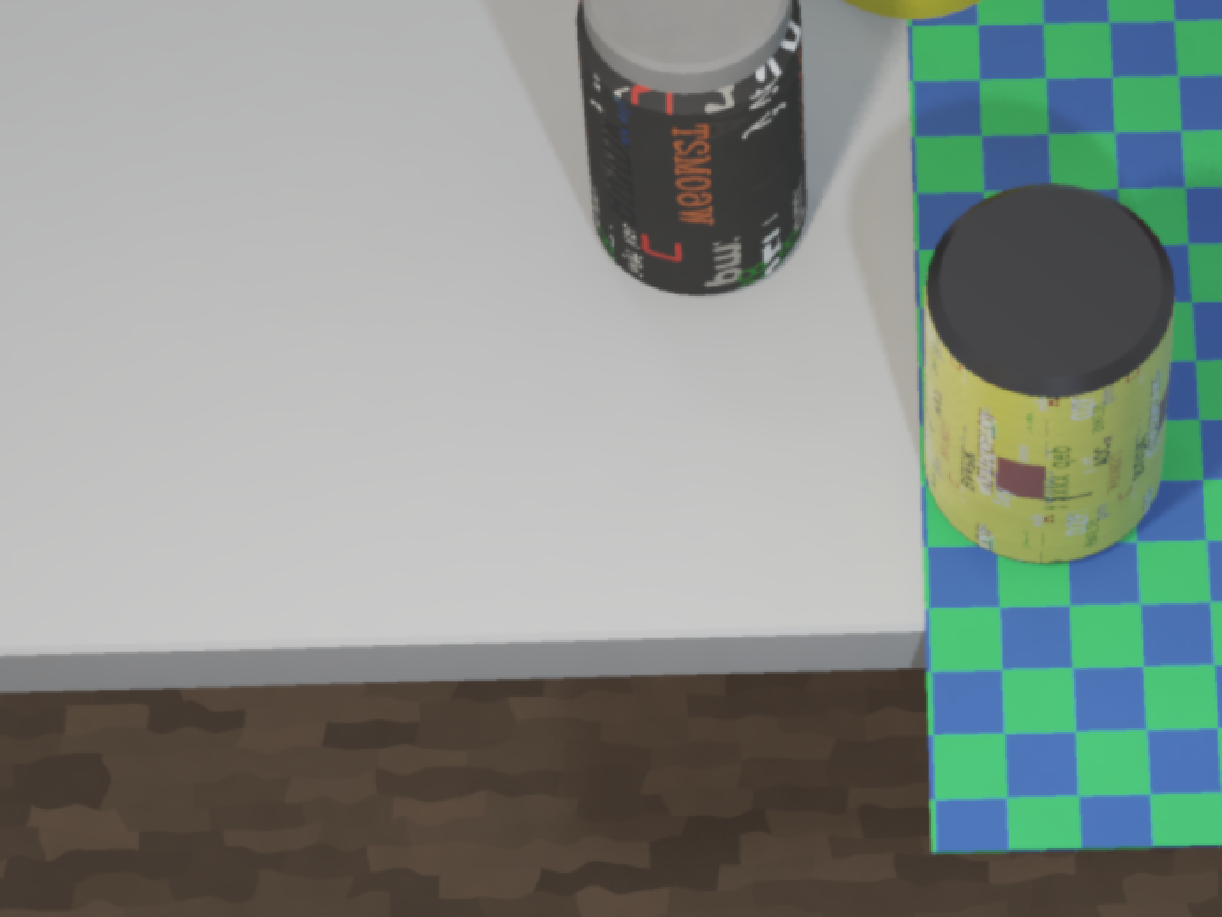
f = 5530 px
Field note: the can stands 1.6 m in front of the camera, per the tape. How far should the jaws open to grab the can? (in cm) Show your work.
Distance from the camera = 160.0 cm (from the question)
Edges: (926, 371), (1168, 375)
Size in the image = sqrt((1168 - 926)^2 + (375 - 371)^2) = 242 px
True size = distance from the camera * size in the image / focal length = 160.0 * 242 / 5530 = 7.0 cm
